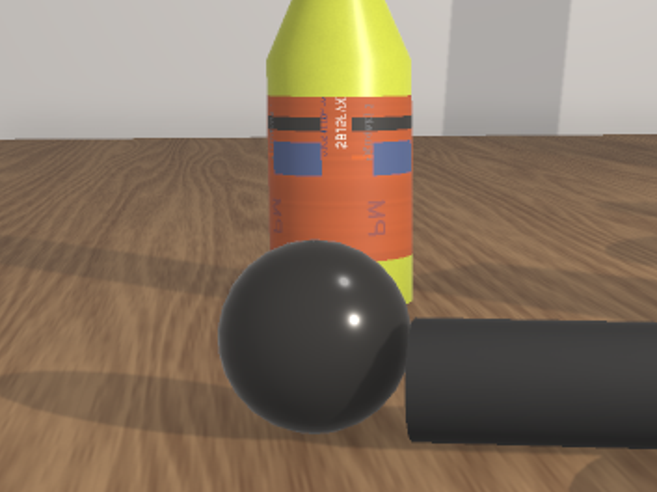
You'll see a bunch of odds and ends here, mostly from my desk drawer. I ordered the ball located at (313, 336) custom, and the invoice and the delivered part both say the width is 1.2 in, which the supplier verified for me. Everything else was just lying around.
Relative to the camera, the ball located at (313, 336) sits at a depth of 9.2 in.
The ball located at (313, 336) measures 1.2 in across.
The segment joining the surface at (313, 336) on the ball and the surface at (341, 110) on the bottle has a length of 5.5 in.
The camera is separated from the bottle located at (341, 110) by 14.2 in.
